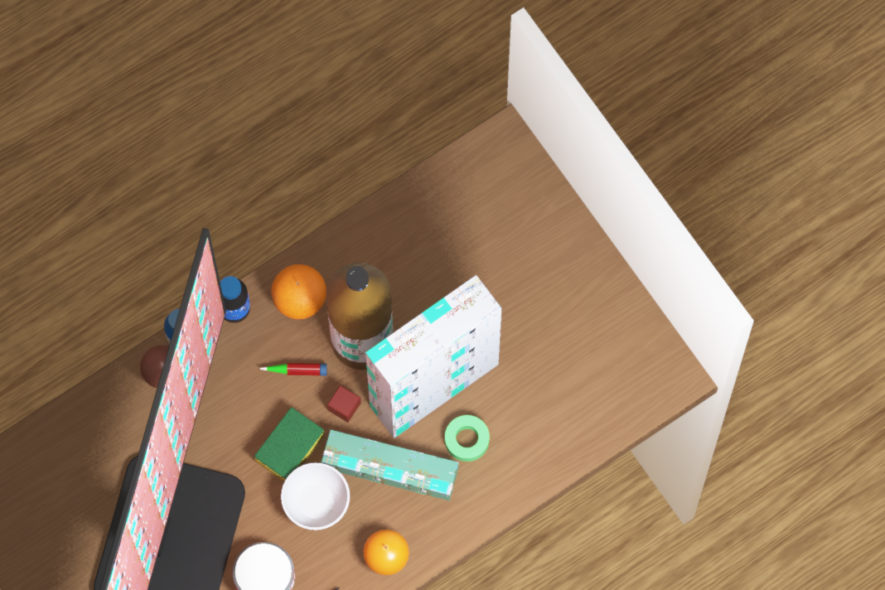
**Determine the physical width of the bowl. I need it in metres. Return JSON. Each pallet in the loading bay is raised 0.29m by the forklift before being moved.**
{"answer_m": 0.09}

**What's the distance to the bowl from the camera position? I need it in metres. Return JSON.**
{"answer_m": 5}

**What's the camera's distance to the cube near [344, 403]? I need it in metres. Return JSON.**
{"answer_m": 5}

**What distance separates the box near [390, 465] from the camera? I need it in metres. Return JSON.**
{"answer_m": 4.97}

